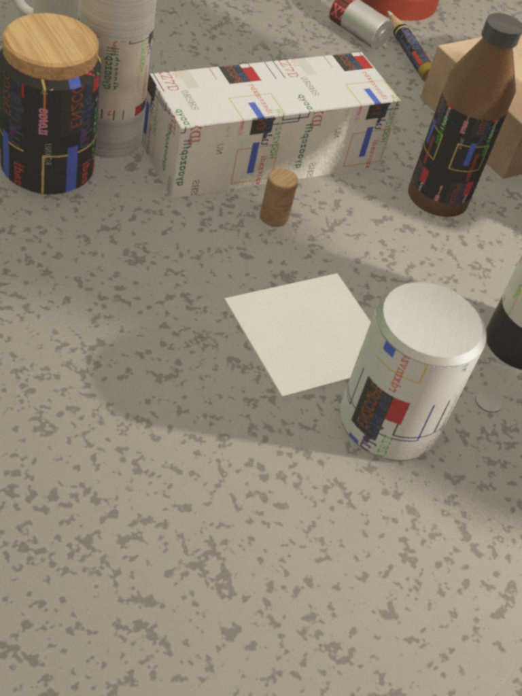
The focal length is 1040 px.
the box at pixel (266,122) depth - 850 mm
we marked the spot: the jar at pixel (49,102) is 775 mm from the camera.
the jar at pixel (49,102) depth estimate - 775 mm
